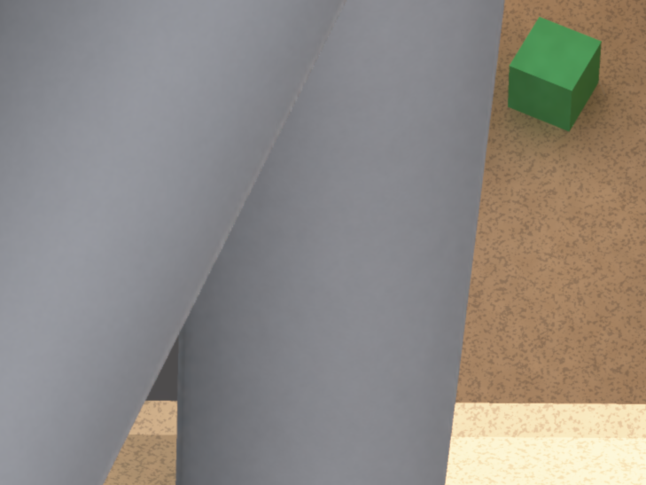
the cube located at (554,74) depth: 1196 mm.
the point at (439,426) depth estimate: 690 mm.
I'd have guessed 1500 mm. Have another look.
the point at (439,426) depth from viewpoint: 690 mm.
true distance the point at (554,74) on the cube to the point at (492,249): 66 mm.
